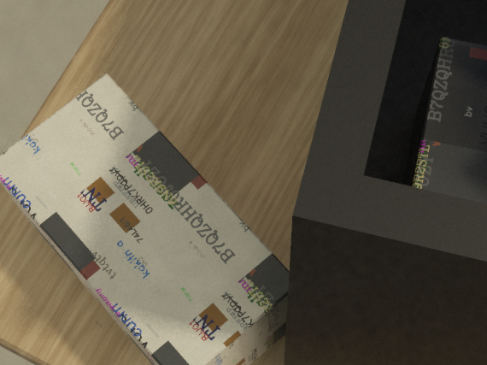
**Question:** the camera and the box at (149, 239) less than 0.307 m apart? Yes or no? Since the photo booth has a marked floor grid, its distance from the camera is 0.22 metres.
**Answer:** yes

